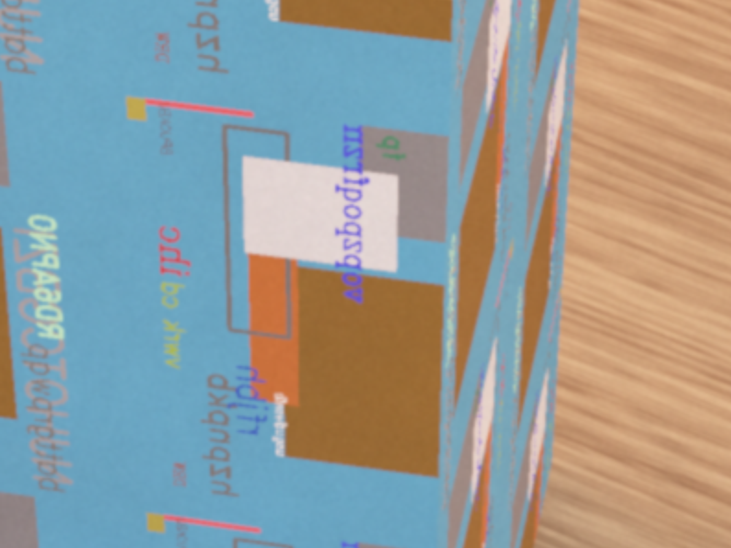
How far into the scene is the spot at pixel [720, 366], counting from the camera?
Around 51.4 centimeters.
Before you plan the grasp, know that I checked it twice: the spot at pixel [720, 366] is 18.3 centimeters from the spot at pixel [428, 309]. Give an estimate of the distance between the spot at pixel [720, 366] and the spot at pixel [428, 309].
18.3 centimeters.
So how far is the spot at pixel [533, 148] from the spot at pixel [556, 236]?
Around 5.1 centimeters.
